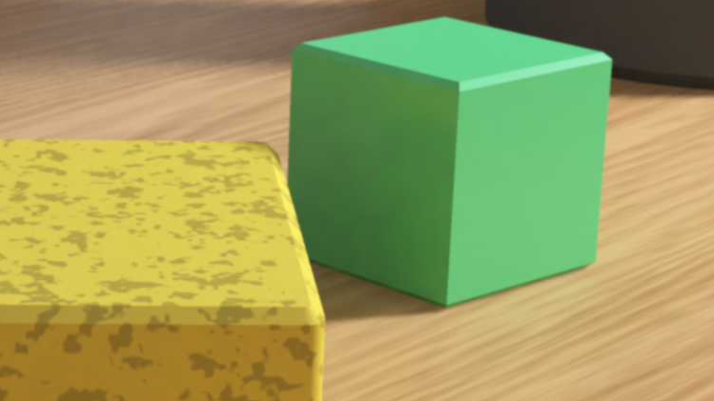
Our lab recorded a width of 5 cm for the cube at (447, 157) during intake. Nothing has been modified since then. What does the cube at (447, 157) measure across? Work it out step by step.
Actual span = 5.0 cm (your figure)
There's nothing to calculate: the width is 5.0 cm.
